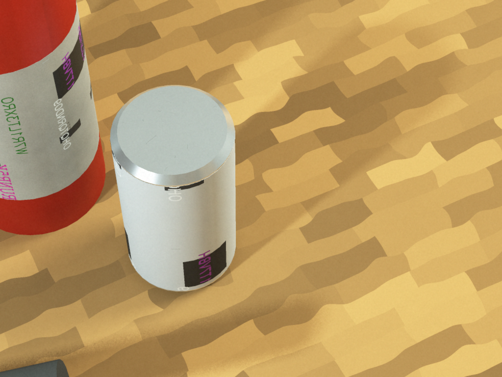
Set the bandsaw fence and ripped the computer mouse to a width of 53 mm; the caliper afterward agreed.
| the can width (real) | 64 mm. |
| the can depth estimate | 581 mm. |
